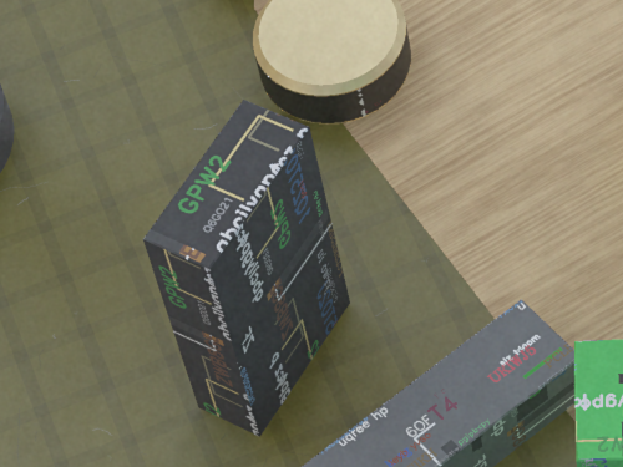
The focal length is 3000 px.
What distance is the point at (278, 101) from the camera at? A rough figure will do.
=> 1.7 m
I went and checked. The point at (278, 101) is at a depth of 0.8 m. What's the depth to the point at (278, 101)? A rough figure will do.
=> 0.8 m
